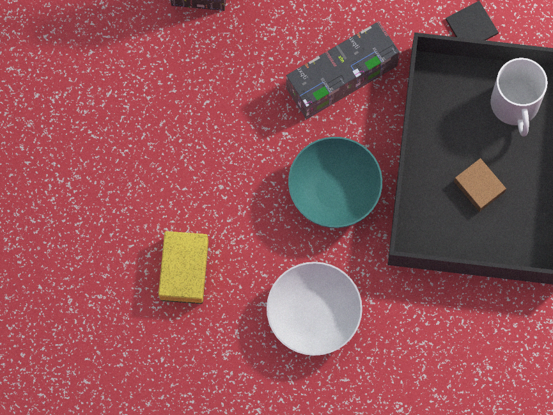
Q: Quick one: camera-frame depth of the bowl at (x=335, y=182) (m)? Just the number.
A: 3.24
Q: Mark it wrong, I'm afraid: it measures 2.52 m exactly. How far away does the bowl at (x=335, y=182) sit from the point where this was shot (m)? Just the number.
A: 2.52
